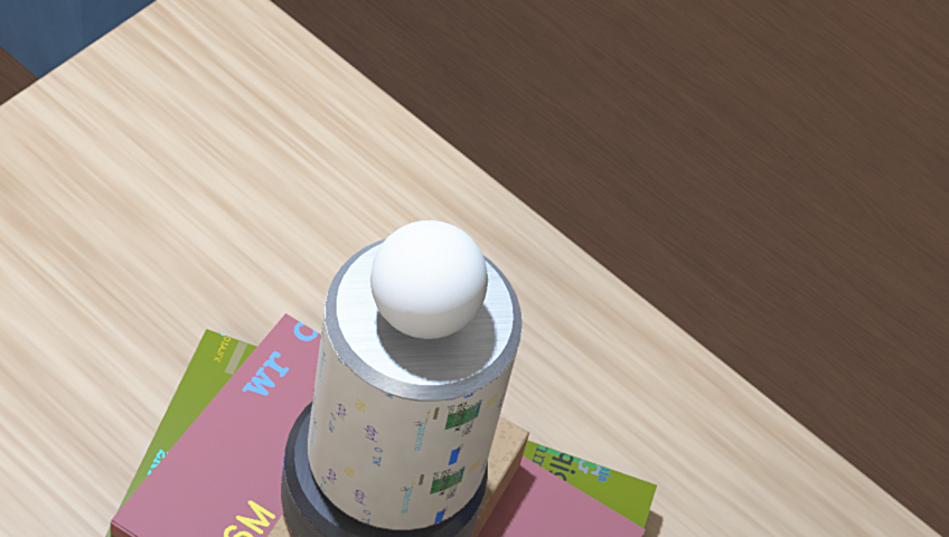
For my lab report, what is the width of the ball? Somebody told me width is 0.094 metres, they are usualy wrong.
Looks like 0.042 metres.
